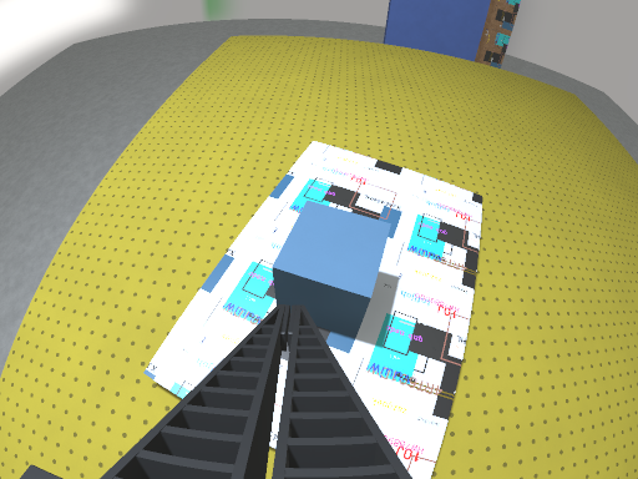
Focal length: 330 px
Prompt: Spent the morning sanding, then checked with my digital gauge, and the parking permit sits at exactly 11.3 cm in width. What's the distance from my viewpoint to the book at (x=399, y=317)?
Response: 18.7 cm

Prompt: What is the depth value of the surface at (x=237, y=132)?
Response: 32.9 cm

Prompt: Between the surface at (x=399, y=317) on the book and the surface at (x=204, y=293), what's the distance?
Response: 11.8 cm

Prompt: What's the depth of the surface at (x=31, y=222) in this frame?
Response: 131 cm

